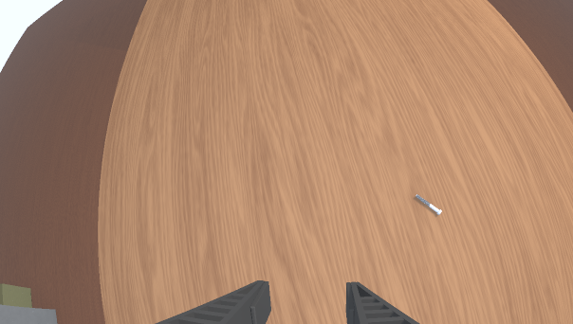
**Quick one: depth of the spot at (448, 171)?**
Roughly 21.6 cm.

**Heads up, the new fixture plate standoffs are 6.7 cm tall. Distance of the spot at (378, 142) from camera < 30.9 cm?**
Yes.

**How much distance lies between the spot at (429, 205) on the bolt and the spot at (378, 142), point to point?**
Roughly 7.2 cm.

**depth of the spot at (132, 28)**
Roughly 193 cm.

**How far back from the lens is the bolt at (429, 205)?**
Roughly 20.3 cm.

